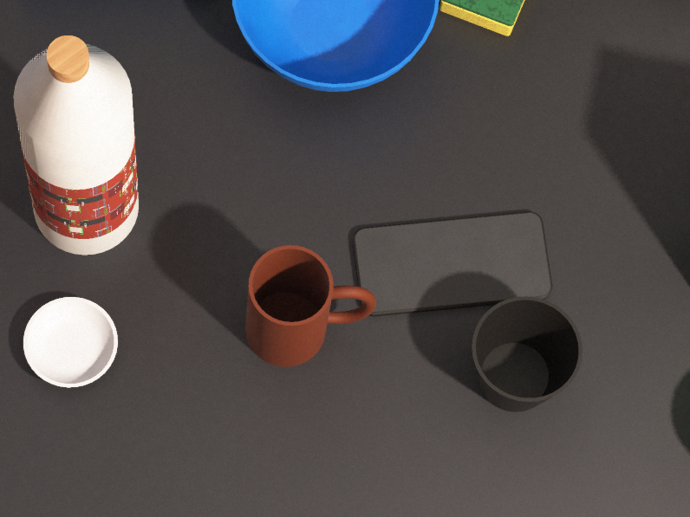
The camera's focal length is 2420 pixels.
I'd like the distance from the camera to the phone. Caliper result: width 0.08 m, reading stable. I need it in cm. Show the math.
Actual span: about 8.0 cm (as stated)
Endpoints: (448, 219), (456, 308)
Span in pixels = sqrt((456 - 448)^2 + (308 - 219)^2) = 89 px
Depth = focal length * actual span / span in pixels = 2420 * 8.0 / 89 = 217.5 cm
